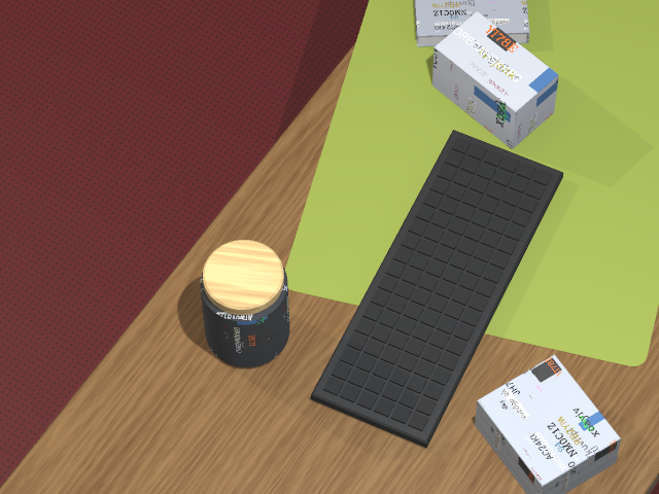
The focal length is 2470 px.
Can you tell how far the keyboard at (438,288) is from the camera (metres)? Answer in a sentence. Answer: The keyboard at (438,288) sits about 2.57 meters away.
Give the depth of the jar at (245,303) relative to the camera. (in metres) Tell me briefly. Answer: Around 2.45 meters.
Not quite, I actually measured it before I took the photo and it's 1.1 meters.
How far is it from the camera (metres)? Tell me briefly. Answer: According to the information above, 1.1 meters.
